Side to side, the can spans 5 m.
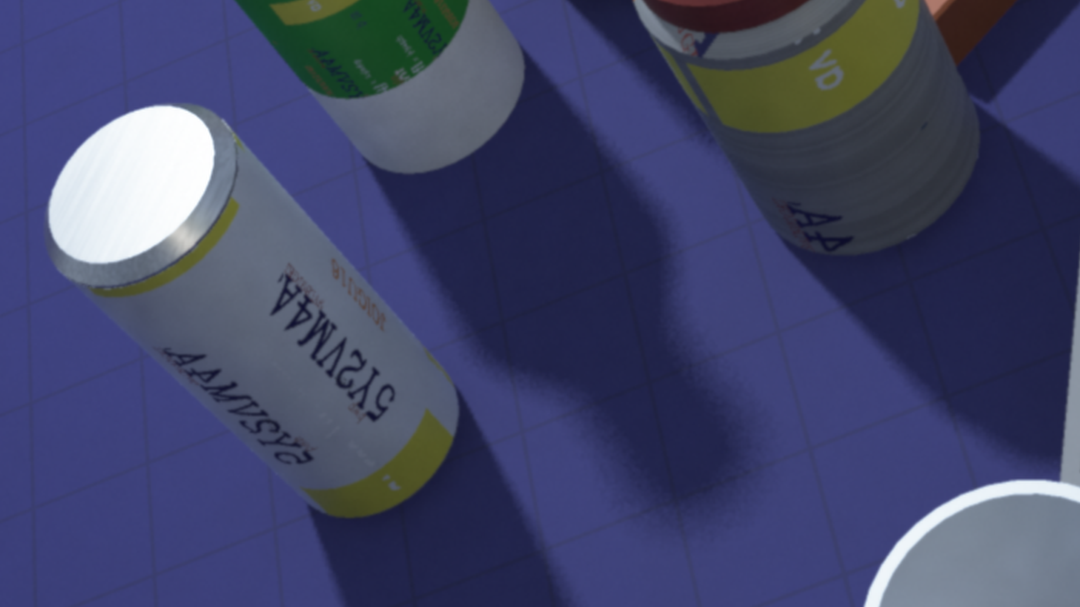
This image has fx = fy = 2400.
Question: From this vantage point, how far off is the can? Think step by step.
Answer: 5 m can't be right, so I'll go by the picture.
Physical span ≈ 5.2 cm
Endpoints: (183, 385), (329, 239)
Span in pixels = √((329 − 183)² + (385 − 239)²) = 206 px
Depth = focal length × physical span / span in pixels = 2400 × 5.2 / 206 = 60.6 cm
